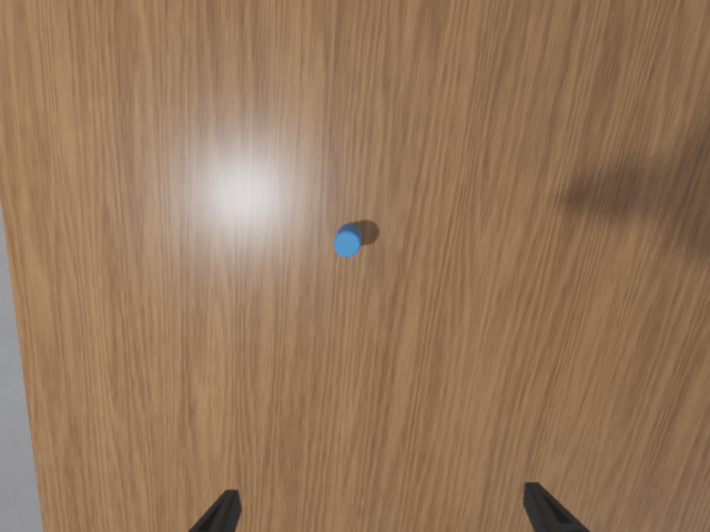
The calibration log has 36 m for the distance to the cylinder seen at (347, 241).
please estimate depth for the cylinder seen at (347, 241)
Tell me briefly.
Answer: Roughly 35.7 cm. The 36 m figure must have the wrong number or unit.
